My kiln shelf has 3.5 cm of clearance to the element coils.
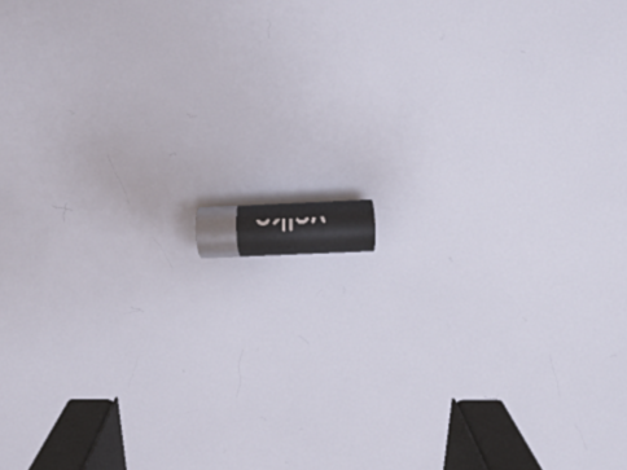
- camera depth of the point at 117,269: 24.1 cm
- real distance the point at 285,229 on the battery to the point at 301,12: 8.2 cm
